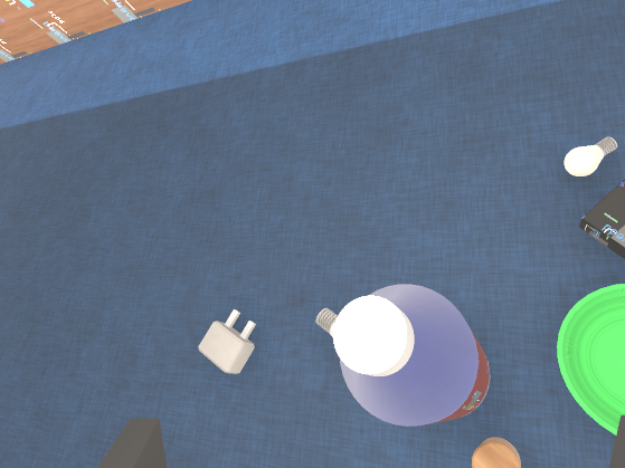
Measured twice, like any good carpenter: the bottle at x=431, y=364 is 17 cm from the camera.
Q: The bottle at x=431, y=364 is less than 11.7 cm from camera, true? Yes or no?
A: No
